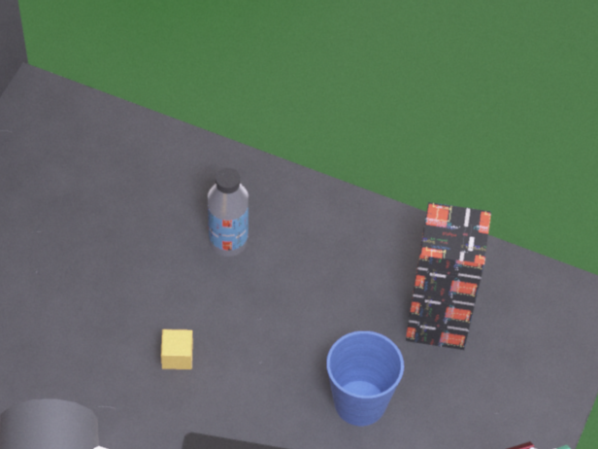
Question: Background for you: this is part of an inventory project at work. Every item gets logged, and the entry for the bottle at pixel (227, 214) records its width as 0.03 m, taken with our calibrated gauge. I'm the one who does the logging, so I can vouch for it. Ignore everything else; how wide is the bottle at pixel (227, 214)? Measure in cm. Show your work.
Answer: True size = 3.0 cm, as given
Answer: 3.0 cm
